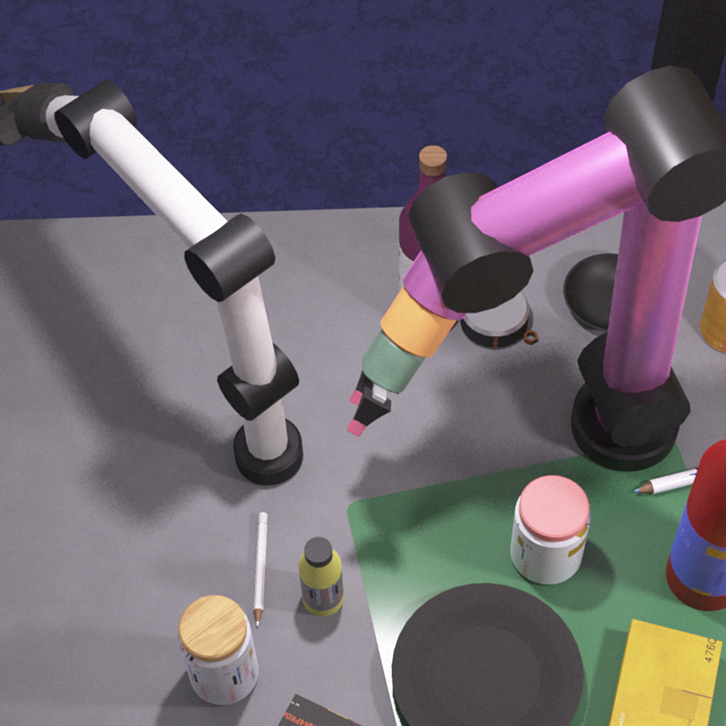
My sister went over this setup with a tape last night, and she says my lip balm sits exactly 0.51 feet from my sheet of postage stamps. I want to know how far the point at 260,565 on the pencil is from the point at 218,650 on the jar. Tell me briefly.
0.6 feet or so.
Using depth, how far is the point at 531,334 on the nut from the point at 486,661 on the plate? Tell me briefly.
Just about 1.4 feet.
